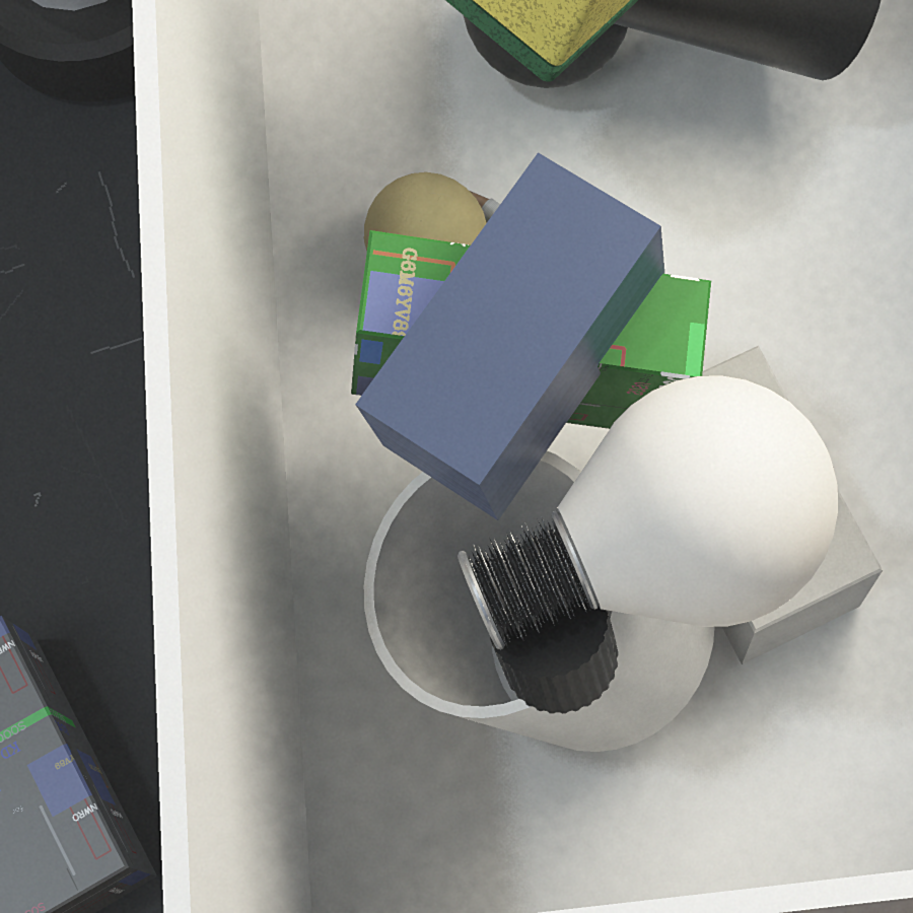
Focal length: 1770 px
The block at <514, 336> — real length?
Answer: approximately 81 millimetres
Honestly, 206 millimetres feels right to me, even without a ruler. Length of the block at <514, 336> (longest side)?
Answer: approximately 81 millimetres
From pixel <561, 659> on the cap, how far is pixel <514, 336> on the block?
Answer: approximately 77 millimetres
